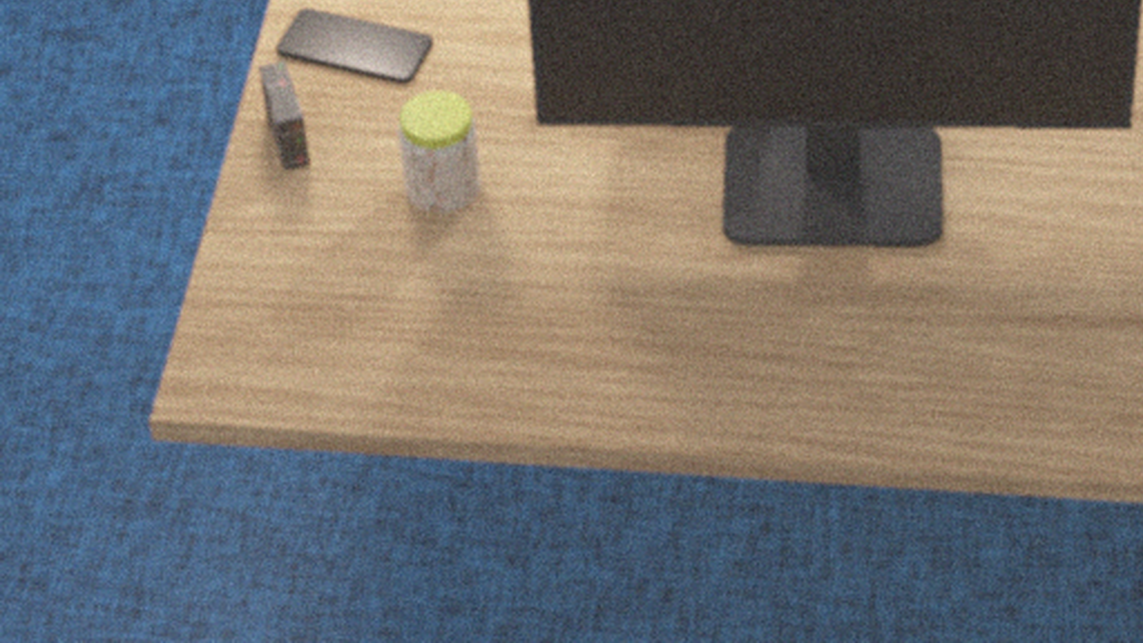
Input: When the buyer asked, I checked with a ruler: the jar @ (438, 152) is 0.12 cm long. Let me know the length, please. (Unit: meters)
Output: That 0.12 cm doesn't fit this picture. I'd estimate 0.12 m.
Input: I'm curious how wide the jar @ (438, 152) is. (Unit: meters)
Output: Roughly 0.07 m.
